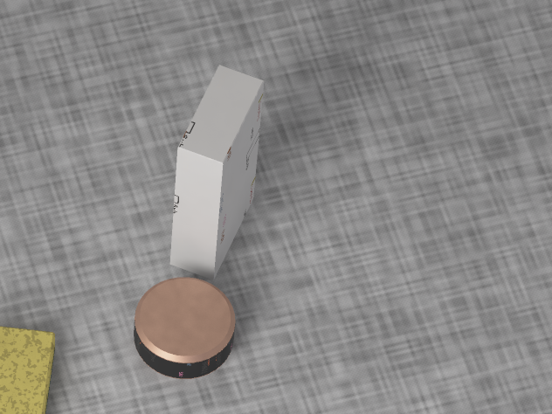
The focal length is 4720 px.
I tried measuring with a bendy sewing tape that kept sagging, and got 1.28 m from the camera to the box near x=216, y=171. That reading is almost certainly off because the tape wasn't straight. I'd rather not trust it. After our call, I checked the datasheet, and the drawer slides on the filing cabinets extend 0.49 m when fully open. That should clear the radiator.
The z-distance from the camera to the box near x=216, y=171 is 3.9 m.
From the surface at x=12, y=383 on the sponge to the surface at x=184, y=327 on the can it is 0.15 m.
